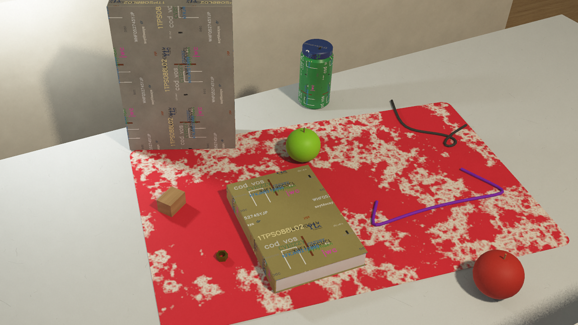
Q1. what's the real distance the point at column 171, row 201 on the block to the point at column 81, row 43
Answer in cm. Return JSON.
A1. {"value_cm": 45.5}

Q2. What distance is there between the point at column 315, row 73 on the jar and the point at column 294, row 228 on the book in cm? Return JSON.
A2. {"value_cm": 37.5}

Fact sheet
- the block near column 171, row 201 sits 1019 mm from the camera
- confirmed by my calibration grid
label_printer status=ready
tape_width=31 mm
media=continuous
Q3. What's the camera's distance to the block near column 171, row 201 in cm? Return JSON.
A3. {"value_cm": 101.9}

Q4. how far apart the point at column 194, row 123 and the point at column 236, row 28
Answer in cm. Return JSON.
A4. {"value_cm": 38}

